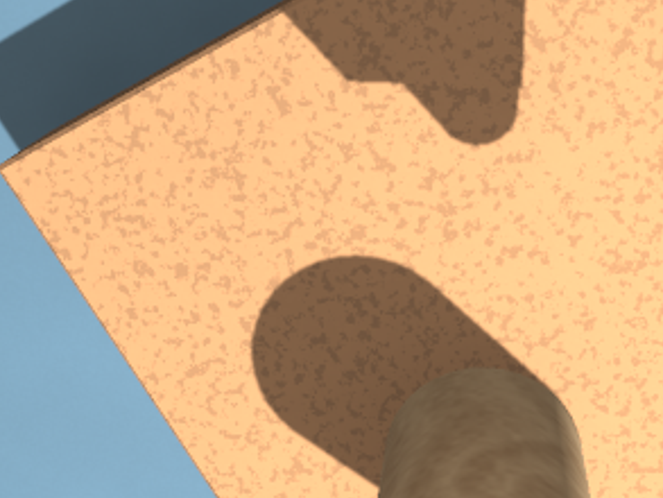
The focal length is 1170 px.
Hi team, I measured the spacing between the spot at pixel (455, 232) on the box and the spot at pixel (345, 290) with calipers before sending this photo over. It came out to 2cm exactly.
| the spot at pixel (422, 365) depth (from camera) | 18.7cm. |
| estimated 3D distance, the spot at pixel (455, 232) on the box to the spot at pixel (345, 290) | 2cm. |
